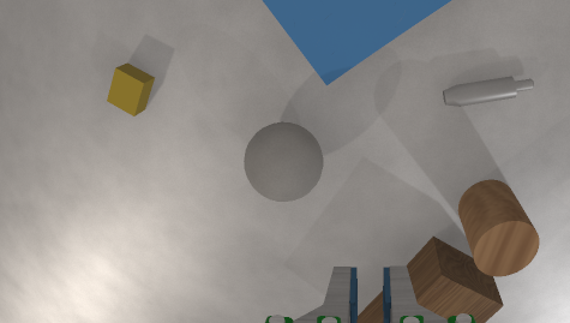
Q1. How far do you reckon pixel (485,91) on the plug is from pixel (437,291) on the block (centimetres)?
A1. 10.6 centimeters.

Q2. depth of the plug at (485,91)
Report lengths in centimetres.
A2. 17.7 centimeters.

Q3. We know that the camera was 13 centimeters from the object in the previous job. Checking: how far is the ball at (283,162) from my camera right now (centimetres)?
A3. 18.3 centimeters.

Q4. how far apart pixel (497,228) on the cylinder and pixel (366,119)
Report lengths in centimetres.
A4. 8.5 centimeters.

